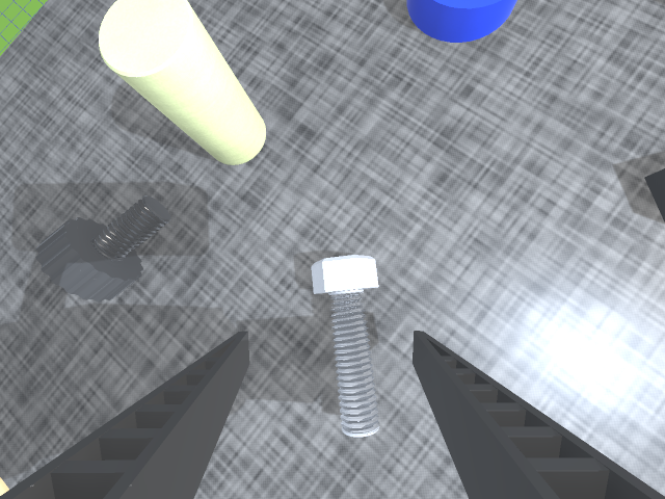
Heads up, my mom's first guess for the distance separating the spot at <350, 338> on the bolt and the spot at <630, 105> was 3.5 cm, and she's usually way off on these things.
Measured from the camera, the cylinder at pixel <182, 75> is 10.2 cm away.
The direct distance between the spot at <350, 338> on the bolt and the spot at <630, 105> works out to 16.7 cm.
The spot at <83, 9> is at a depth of 19.4 cm.
